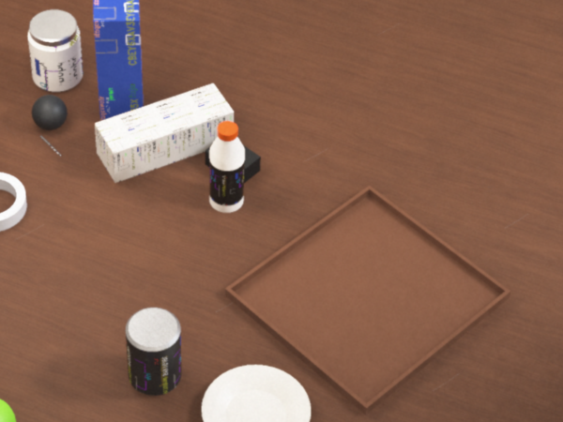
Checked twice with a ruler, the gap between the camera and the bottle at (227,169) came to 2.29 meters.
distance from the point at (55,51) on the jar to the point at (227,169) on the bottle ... 0.38 meters
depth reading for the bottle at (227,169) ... 2.29 meters
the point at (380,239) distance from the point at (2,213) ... 0.57 meters
